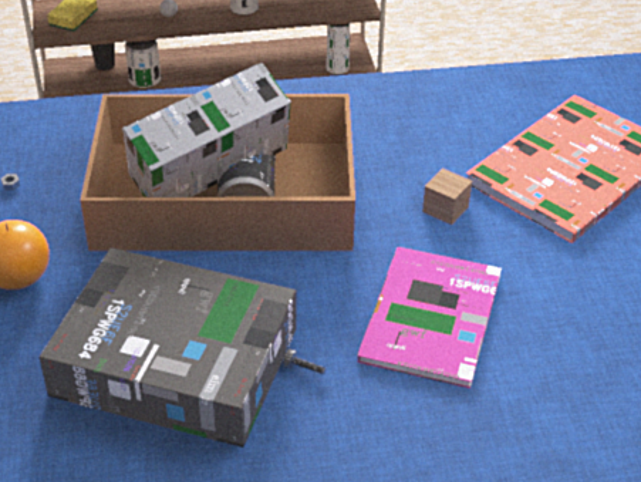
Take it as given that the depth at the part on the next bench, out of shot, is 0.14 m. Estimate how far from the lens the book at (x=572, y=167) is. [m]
1.39 m
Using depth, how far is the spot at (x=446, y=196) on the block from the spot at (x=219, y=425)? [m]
0.4 m
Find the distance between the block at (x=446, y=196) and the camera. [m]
1.31 m
